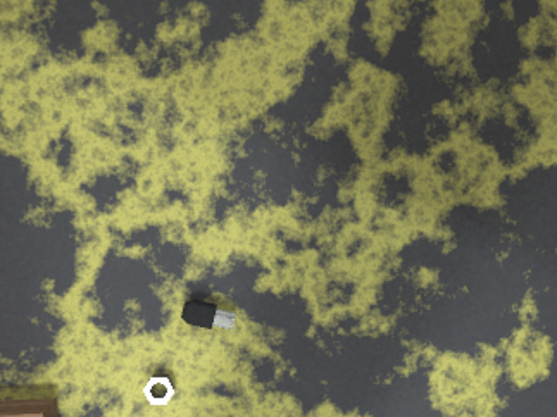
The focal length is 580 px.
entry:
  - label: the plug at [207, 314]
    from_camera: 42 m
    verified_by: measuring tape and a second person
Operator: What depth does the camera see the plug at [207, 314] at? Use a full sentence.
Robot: Roughly 42 centimeters. The 42 m figure must have the wrong number or unit.
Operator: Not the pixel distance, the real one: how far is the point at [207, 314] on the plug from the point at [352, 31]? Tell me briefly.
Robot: Looks like 23 centimeters.
